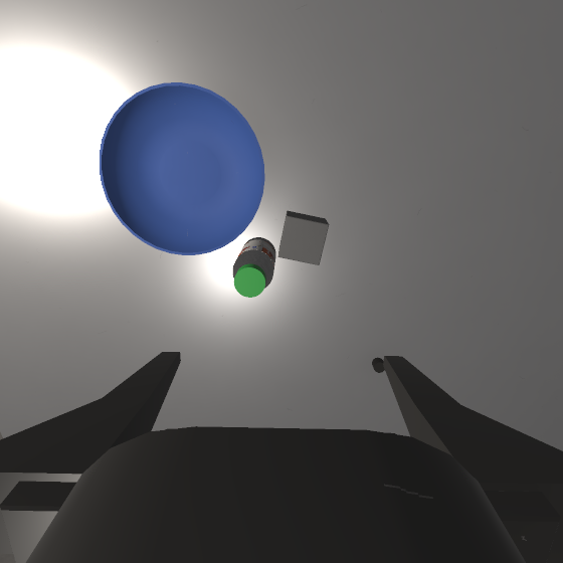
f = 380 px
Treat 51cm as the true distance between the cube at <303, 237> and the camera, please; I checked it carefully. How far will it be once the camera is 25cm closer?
26cm
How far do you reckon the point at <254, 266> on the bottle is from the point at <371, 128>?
25.7cm
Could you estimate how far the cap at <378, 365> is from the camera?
61.1cm
